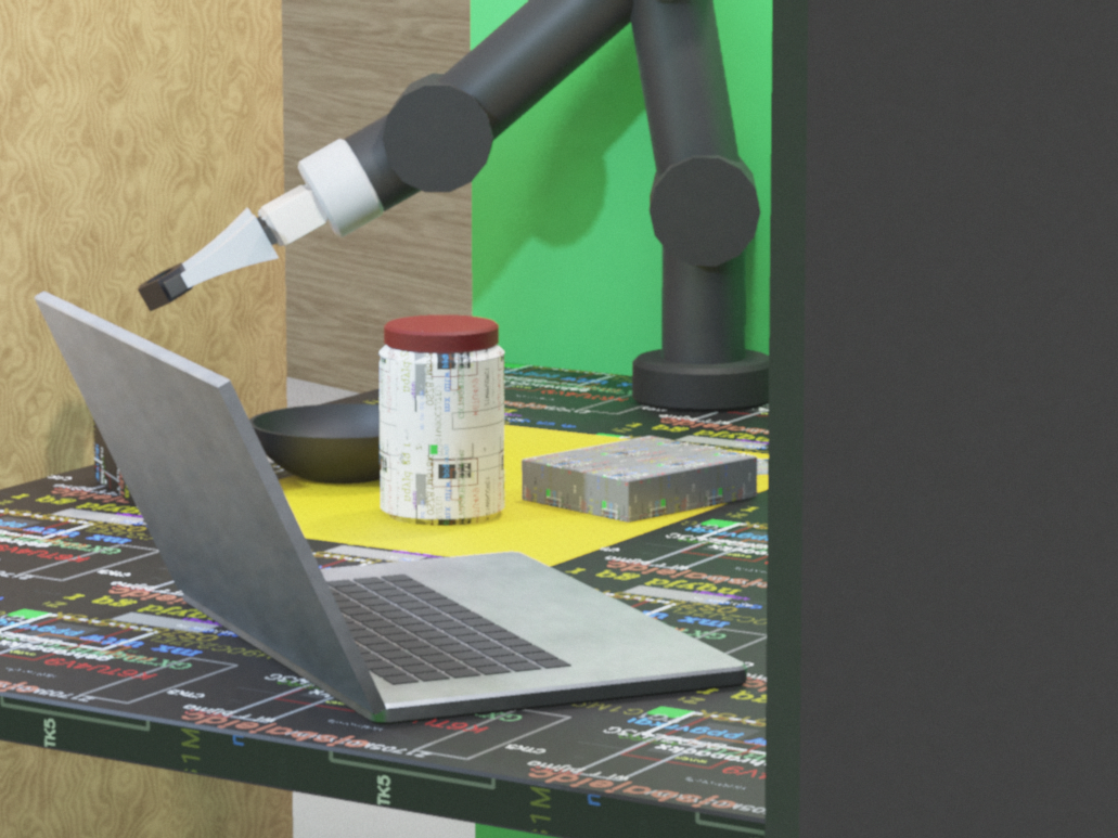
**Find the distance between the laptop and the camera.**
The laptop sits about 8.4 ft away.

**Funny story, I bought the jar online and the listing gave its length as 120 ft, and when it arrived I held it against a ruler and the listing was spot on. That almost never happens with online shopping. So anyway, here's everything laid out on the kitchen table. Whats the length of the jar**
It looks closer to 0.5 ft, so I'd double-check that 120 ft.

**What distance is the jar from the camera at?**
Around 9.3 ft.

